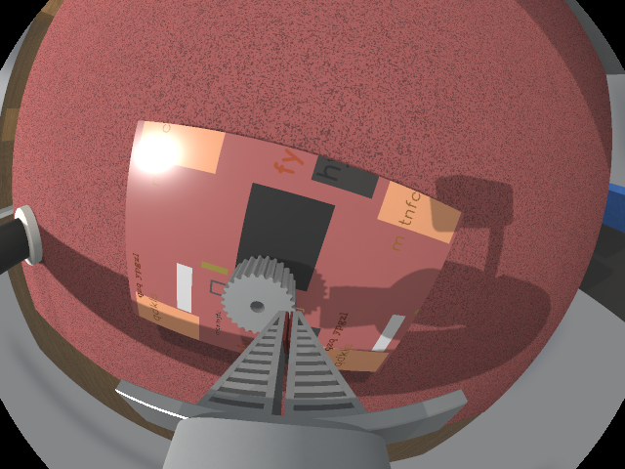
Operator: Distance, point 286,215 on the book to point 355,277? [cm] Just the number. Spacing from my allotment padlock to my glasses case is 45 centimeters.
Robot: 6
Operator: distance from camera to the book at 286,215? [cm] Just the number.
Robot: 12
